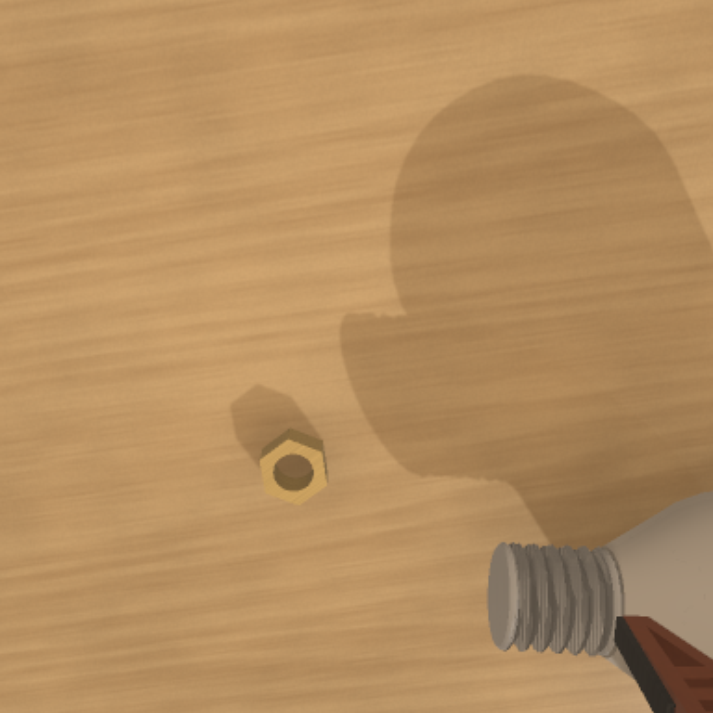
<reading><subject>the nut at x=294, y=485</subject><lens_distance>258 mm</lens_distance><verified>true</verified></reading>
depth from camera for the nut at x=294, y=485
258 mm
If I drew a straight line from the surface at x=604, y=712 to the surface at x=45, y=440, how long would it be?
224 mm
